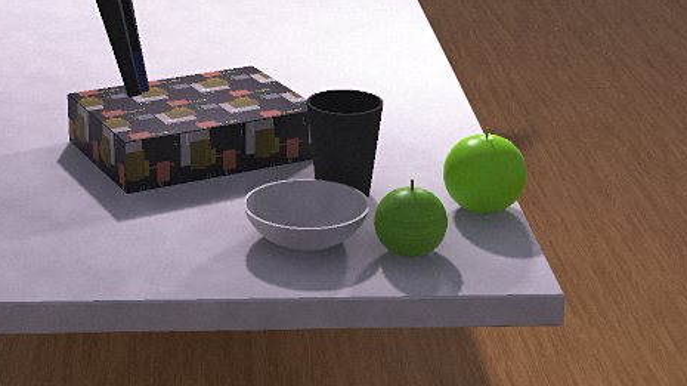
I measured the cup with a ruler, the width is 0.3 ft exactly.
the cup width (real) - 0.3 ft.
